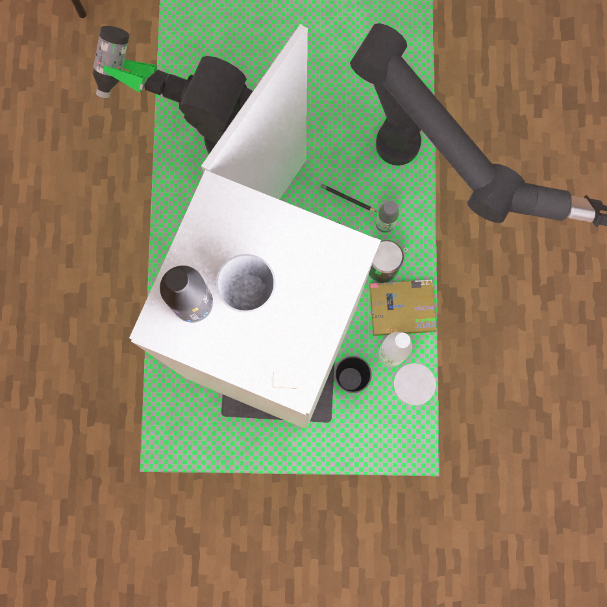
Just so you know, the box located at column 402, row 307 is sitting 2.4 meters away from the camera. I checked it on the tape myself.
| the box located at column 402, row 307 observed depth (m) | 2.4 |
